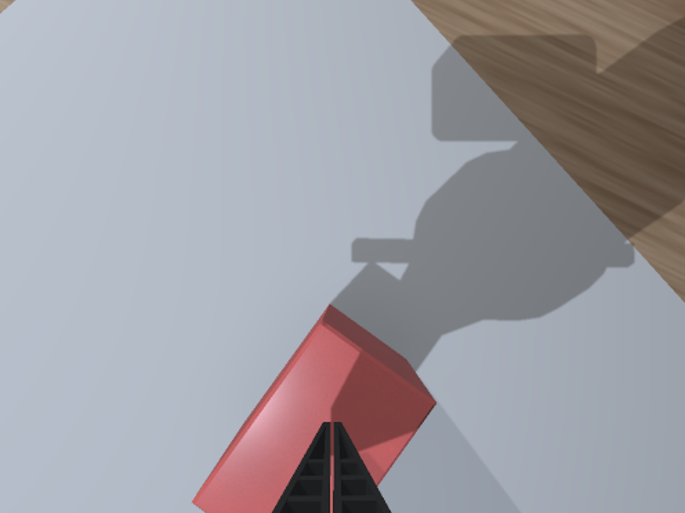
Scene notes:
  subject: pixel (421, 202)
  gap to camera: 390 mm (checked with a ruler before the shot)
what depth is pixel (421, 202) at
390 mm
